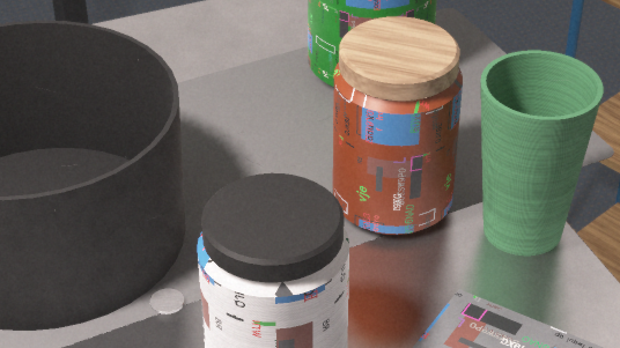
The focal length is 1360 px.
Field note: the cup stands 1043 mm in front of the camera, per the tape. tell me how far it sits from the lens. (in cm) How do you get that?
Depth = 104.3 cm (your figure)
There's nothing to calculate: the depth is 104.3 cm.
